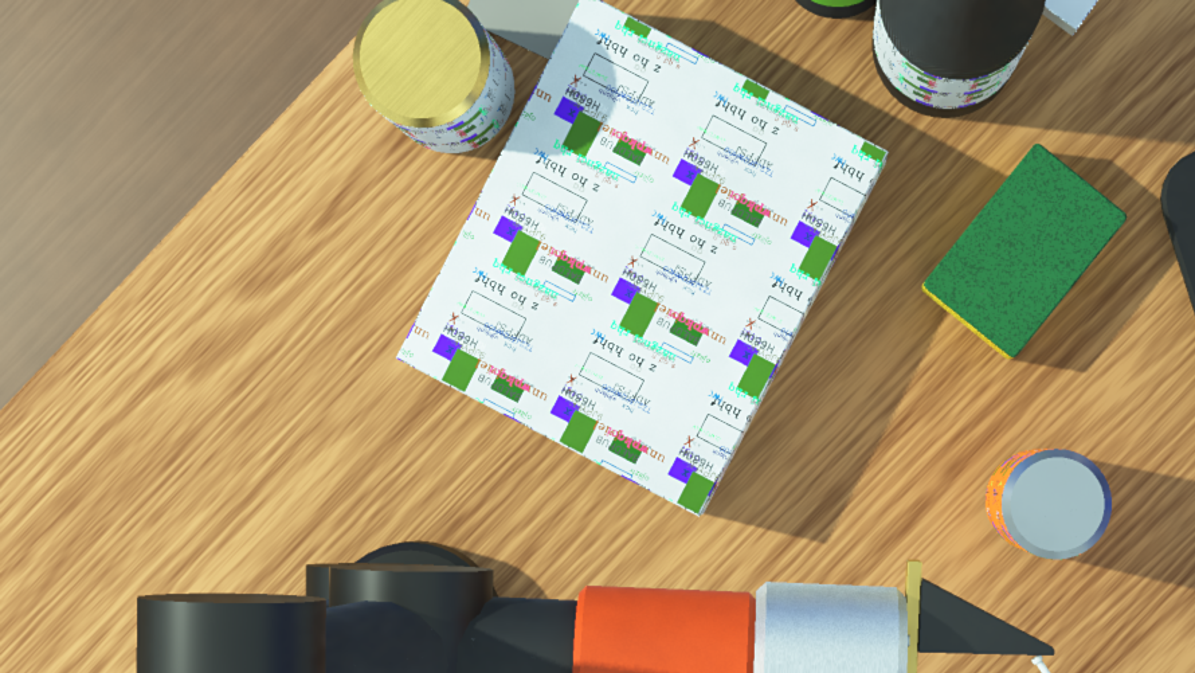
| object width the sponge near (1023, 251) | 6 cm |
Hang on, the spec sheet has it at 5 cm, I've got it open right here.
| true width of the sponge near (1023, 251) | 5 cm |
